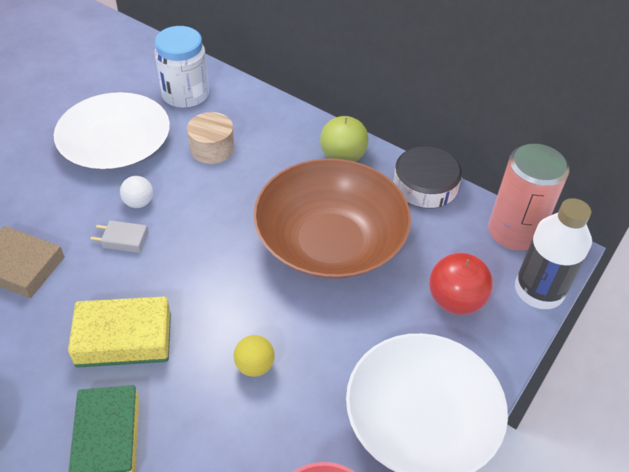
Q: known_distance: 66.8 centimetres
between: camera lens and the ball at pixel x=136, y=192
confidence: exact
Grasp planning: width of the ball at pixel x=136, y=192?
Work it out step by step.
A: Depth = 66.8 cm, as given
Edges: (124, 180), (147, 203)
Apparent size = √((147 − 124)² + (203 − 180)²) = 33 px
Focal length ≈ 720 px
Actual size = depth × apparent size ÷ focal length = 66.8 × 33 ÷ 720 = 3.1 cm
